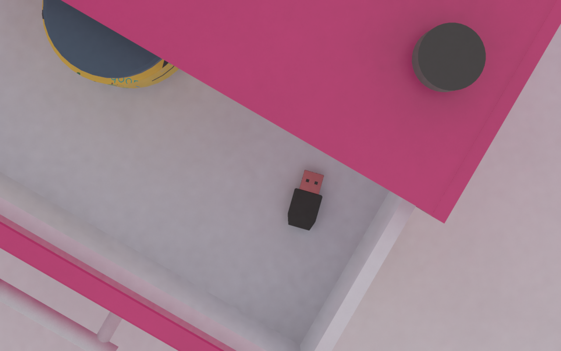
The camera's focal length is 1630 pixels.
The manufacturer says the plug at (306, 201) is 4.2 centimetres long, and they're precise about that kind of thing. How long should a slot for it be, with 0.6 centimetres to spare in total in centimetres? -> 4.8
